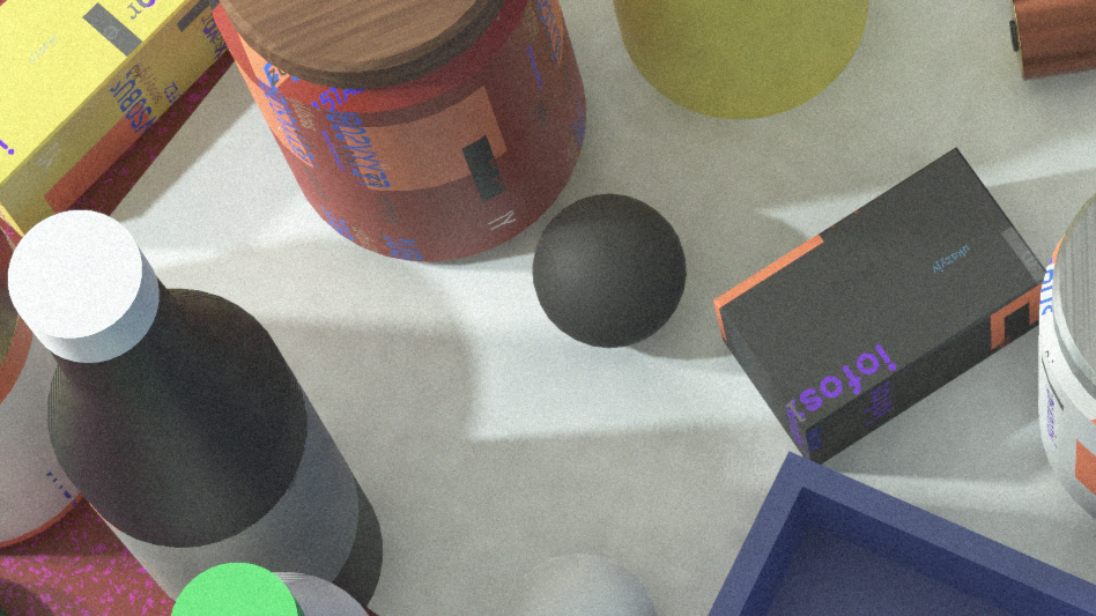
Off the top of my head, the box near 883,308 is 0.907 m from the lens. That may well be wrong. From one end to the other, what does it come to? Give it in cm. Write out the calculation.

Depth ≈ 101.6 cm
Edge pixels: (757, 389), (1012, 225)
Apparent size = sqrt((1012 - 757)^2 + (389 - 225)^2) = 303 px
Focal length ≈ 3720 px
Real size = depth * apparent size / focal length = 101.6 * 303 / 3720 = 8.3 cm
